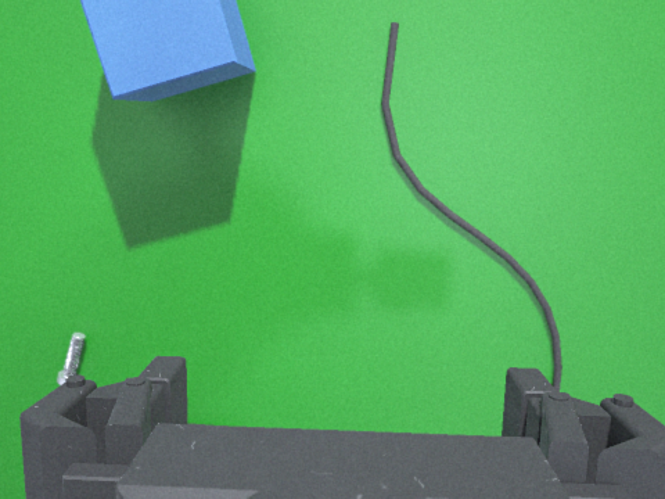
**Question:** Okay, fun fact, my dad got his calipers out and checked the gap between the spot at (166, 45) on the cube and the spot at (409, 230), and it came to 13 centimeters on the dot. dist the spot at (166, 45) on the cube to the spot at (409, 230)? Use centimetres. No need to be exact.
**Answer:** 13 centimeters

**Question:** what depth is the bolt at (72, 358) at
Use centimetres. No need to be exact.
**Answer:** 29 centimeters

